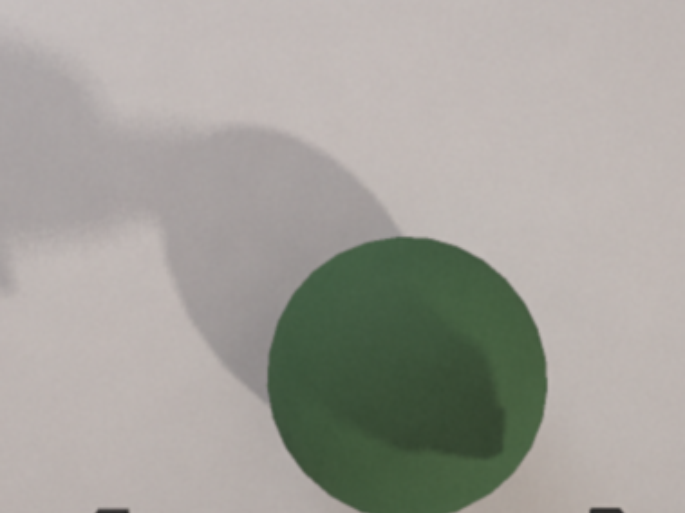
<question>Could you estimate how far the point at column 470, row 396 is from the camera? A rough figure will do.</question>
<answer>I'd say 5 inches.</answer>
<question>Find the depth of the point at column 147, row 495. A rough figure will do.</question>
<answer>Its depth is about 7 inches.</answer>
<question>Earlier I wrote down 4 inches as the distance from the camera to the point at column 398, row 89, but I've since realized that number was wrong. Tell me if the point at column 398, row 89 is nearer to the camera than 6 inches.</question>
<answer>No</answer>
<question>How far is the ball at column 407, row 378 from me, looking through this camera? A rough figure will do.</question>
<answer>5 inches from the camera.</answer>
